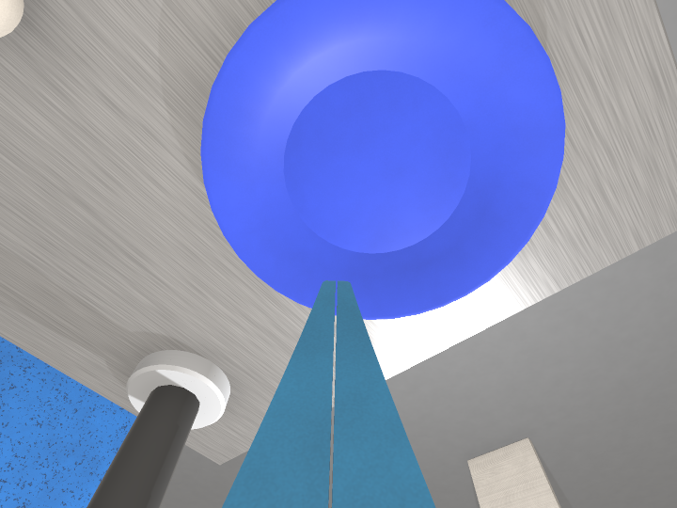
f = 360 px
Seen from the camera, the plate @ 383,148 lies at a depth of 223 mm.
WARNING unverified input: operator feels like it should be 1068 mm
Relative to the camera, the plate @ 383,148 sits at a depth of 223 mm.
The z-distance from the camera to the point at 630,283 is 1255 mm.
